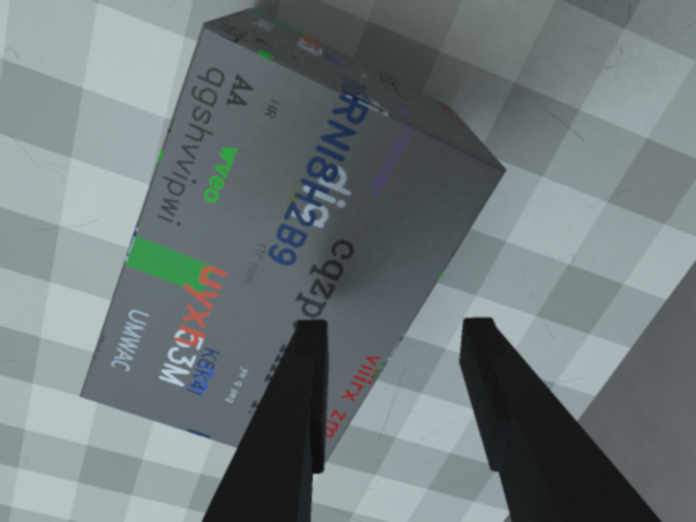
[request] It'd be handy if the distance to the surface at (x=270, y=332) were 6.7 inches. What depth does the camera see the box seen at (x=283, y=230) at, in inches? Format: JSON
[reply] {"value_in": 5.5}
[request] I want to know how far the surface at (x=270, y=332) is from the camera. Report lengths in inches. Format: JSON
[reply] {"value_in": 6}
